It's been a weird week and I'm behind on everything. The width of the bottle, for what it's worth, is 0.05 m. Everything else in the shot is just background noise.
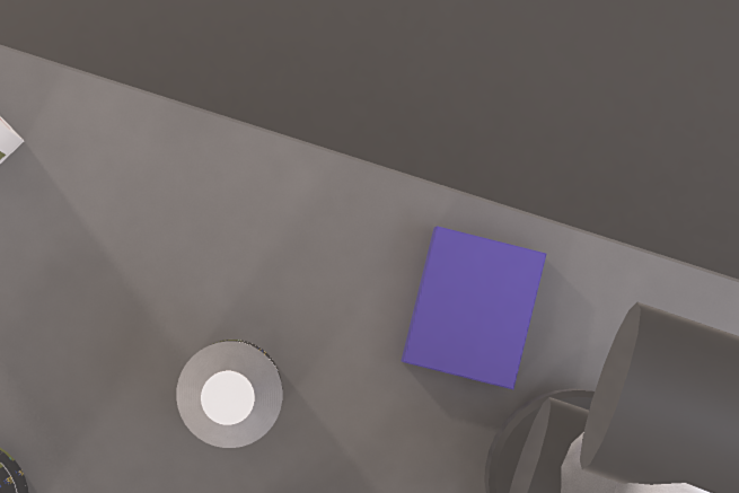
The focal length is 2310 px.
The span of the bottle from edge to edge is 0.05 m.
